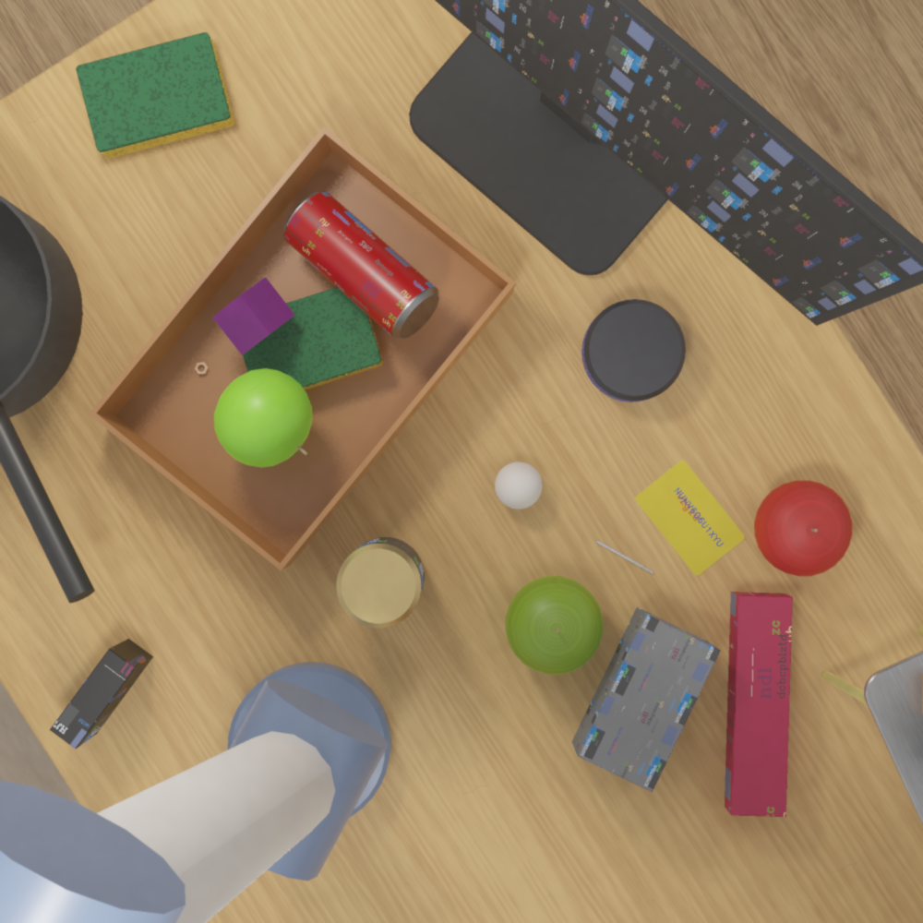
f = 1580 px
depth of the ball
approximately 1.31 meters
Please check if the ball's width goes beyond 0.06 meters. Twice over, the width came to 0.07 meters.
yep
